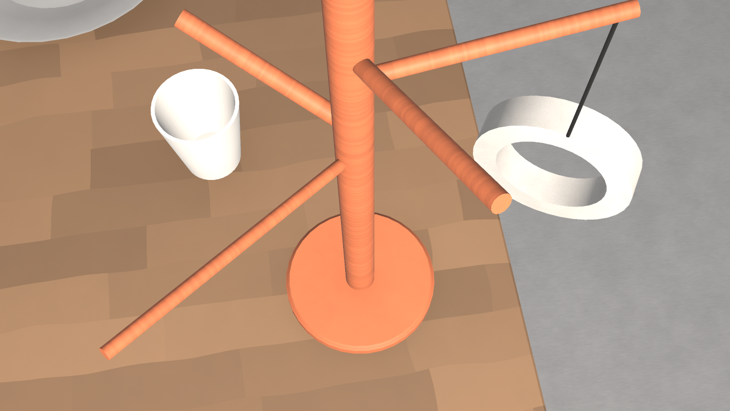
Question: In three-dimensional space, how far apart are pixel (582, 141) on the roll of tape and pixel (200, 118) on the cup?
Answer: 33.8 cm

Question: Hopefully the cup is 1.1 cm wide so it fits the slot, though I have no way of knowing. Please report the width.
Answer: 9 cm

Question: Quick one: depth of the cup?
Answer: 70.1 cm

